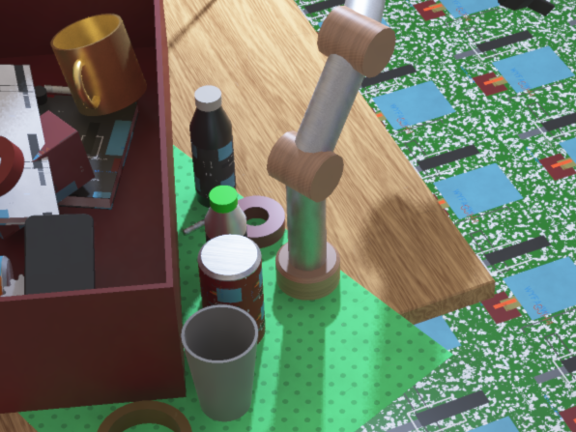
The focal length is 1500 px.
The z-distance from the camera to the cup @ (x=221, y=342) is 1.6 m.
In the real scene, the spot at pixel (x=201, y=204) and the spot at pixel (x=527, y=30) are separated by 1.4 m, point to point.
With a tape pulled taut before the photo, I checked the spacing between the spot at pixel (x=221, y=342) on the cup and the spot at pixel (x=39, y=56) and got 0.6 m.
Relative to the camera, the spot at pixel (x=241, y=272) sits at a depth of 1.5 m.
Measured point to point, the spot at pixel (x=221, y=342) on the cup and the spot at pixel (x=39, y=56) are 0.6 m apart.
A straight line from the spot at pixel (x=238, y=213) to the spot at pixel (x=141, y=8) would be 0.4 m long.
